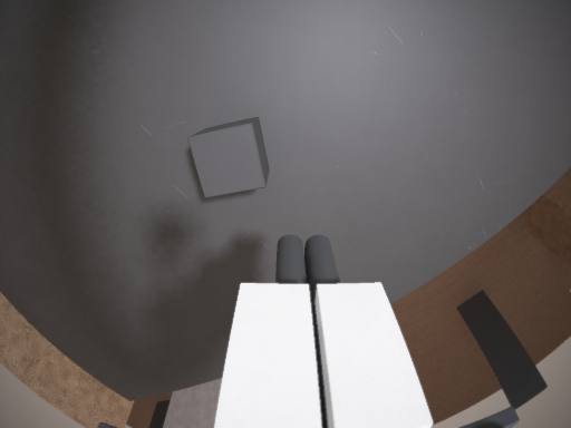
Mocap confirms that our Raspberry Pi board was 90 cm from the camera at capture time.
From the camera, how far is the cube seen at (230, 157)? around 20.8 cm
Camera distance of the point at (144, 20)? around 19.8 cm
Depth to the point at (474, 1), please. around 17.9 cm
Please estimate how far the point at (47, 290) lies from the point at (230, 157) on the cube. around 46.8 cm
